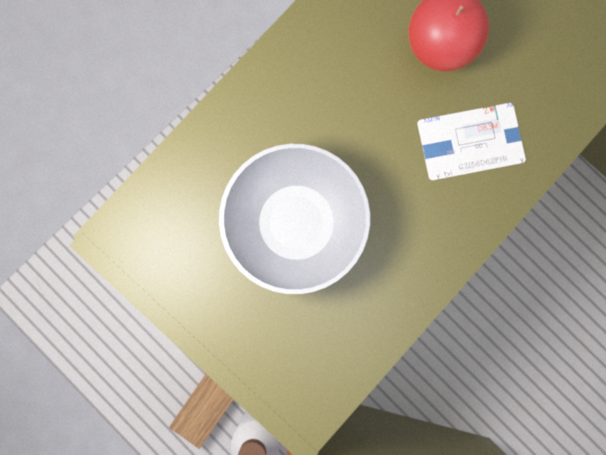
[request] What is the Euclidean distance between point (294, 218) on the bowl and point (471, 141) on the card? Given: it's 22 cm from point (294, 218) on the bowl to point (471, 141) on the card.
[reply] 22 cm
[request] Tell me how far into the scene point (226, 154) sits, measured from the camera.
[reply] 60.9 cm
